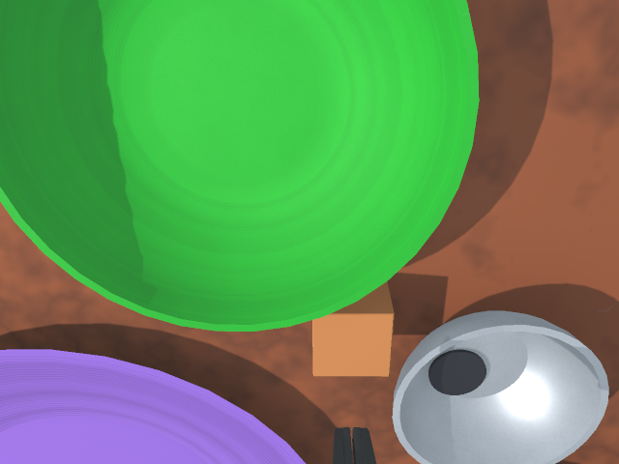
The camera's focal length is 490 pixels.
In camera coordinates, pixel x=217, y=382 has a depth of 9.4 in.
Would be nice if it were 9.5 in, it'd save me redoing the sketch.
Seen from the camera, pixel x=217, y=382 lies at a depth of 9.4 in.
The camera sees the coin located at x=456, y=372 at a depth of 8.8 in.
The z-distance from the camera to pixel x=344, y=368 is 7.6 in.
